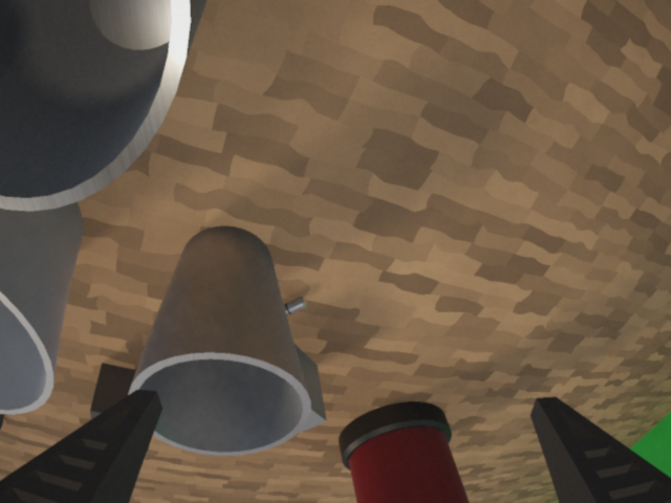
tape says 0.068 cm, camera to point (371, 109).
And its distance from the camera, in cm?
0.068 cm can't be right. It looks like about 17.8 cm.

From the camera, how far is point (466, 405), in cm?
Approximately 32.9 cm

